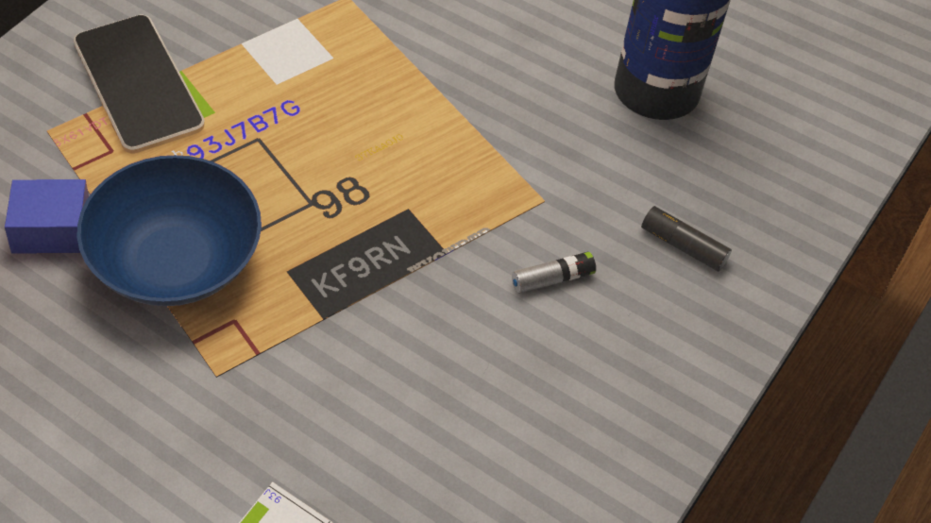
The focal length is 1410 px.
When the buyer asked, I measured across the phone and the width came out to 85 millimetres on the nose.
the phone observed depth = 1410 millimetres
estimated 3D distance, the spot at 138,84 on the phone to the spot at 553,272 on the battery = 452 millimetres
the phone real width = 85 millimetres
